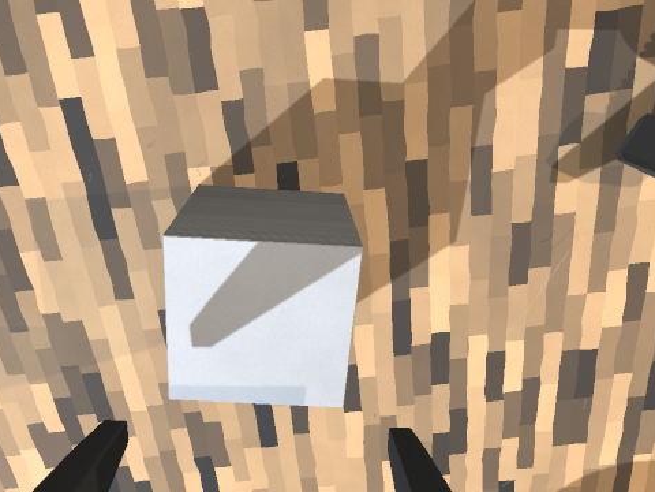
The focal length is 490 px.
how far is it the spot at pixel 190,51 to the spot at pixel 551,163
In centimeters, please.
approx. 14.2cm
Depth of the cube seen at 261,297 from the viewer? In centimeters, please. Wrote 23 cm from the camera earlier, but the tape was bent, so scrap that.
approx. 14.4cm
